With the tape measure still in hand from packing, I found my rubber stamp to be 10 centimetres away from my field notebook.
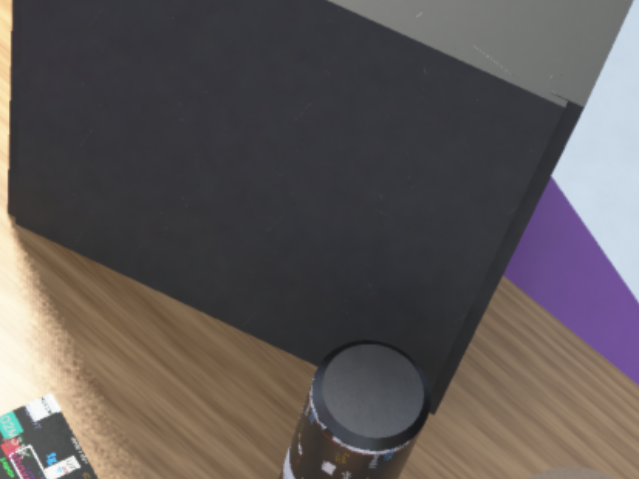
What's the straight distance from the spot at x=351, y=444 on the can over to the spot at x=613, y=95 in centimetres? 132.2cm
